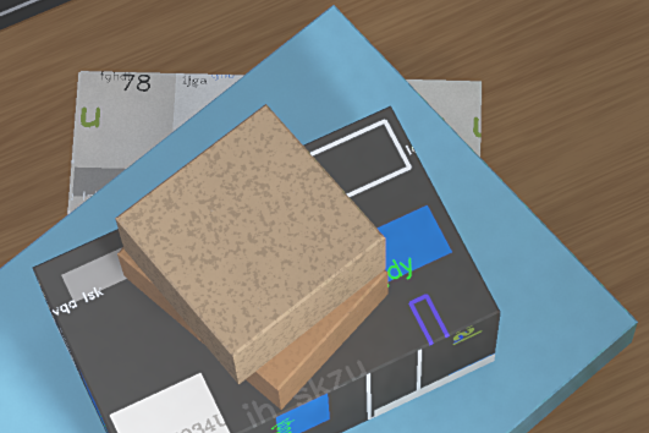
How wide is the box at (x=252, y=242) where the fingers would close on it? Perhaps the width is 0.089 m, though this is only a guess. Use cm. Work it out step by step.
Distance from the camera ≈ 79.8 cm
Endpoints: (171, 305), (332, 179)
Size in pixels = √((332 - 171)² + (305 - 179)²) = 204 px
Focal length ≈ 2450 px
Actual size = distance from the camera · size in pixels / focal length = 79.8 · 204 / 2450 = 6.6 cm
